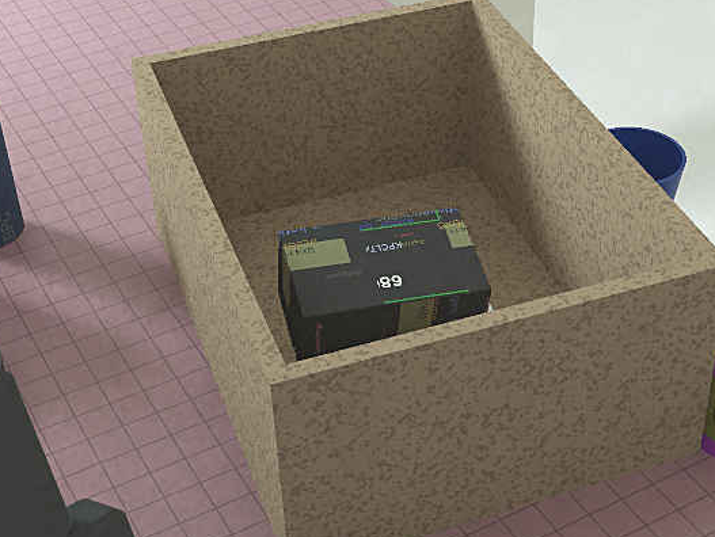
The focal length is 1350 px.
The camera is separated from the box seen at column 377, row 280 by 89.4 cm.
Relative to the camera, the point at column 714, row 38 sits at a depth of 296.2 cm.
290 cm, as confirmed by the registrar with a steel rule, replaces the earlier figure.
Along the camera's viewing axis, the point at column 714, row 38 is 290 cm out.
